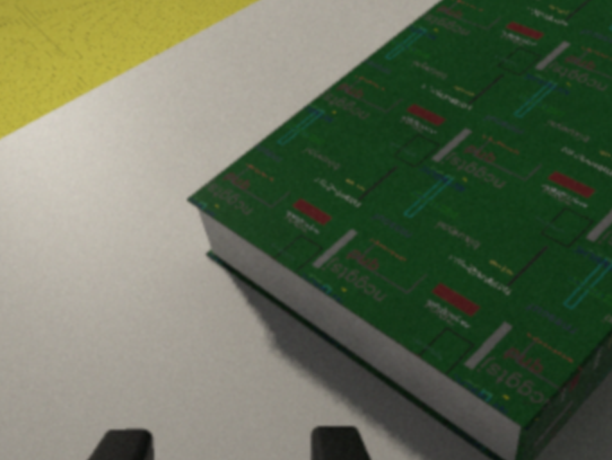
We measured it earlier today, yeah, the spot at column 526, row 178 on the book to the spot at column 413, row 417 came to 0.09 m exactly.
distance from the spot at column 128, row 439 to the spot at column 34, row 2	2.059 m
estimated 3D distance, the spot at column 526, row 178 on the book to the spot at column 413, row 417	0.09 m
